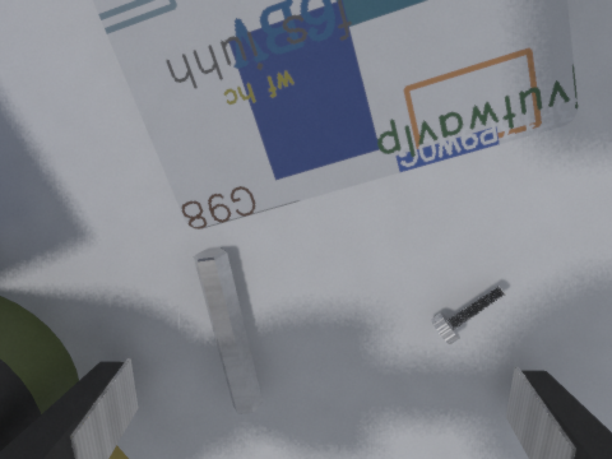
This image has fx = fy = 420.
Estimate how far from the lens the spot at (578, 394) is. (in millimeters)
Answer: 107
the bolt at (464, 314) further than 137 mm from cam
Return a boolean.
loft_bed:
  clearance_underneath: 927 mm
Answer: false
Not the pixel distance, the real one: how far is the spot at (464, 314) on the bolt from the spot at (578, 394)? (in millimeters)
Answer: 42
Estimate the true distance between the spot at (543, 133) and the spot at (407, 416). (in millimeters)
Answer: 77
